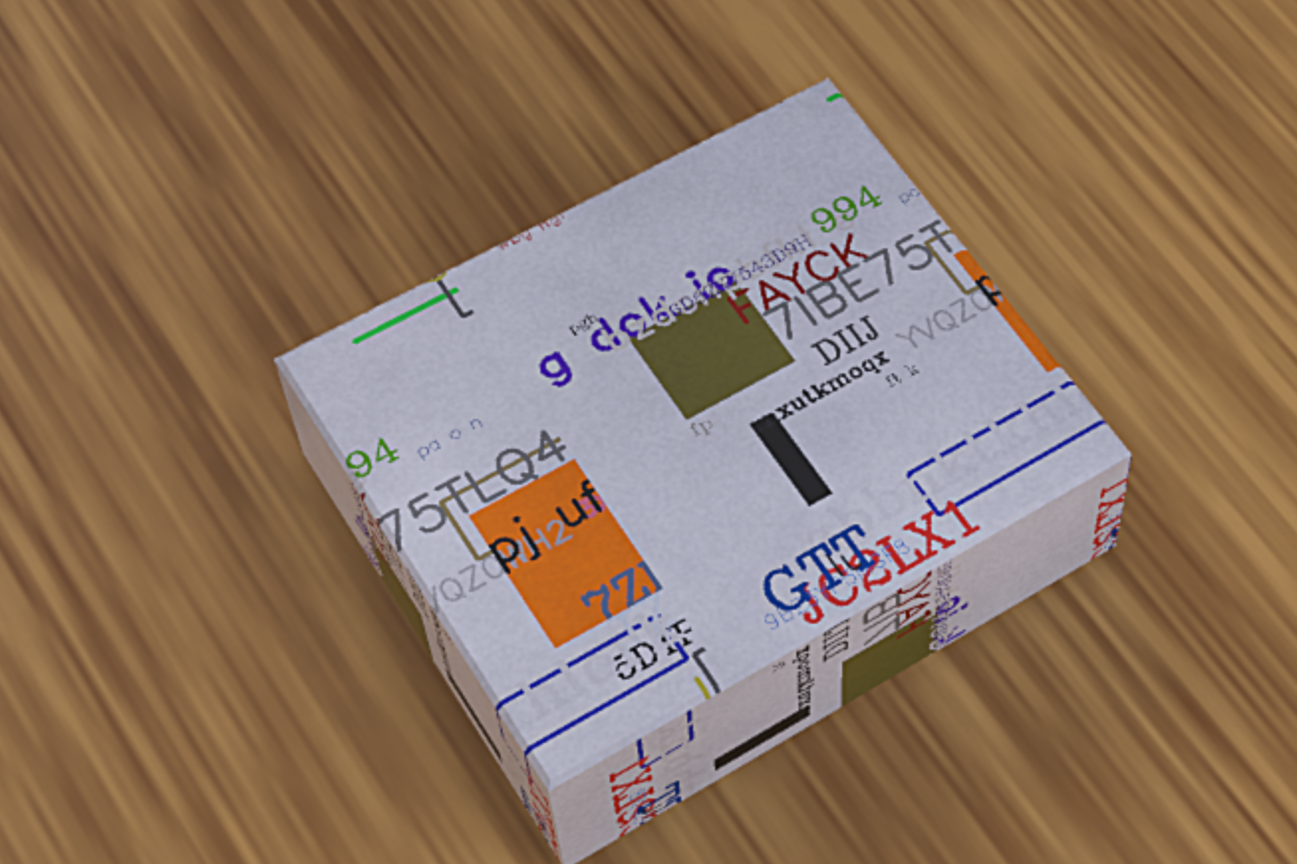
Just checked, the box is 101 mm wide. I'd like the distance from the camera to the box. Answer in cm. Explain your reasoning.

Actual span ~ 10.1 cm (as stated)
Edge pixels: (410, 619), (990, 278)
Span in the image = sqrt((990 - 410)**2 + (619 - 278)**2) = 673 px
Focal length ~ 2850 px
Depth = focal length * actual span / span in the image = 2850 * 10.1 / 673 = 42.8 cm
